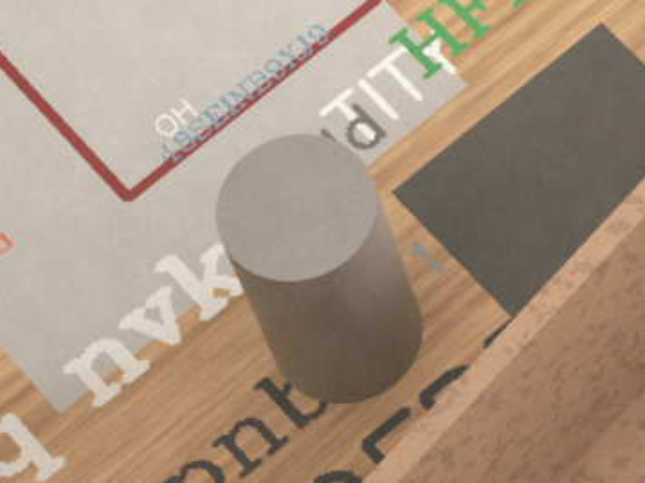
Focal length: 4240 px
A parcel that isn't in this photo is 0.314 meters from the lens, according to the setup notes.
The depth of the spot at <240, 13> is 1.047 meters.
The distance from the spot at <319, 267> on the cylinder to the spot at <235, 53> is 0.12 meters.
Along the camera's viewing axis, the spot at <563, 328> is 0.919 meters out.
